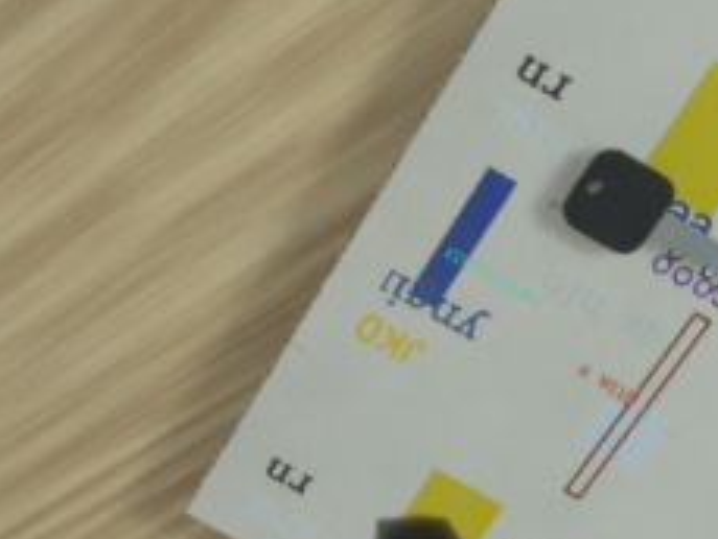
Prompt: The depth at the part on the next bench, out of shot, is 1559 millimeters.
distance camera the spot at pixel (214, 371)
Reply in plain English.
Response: 377 millimeters from the camera.

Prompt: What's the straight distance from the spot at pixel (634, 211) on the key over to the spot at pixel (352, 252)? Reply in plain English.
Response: About 71 millimeters apart.

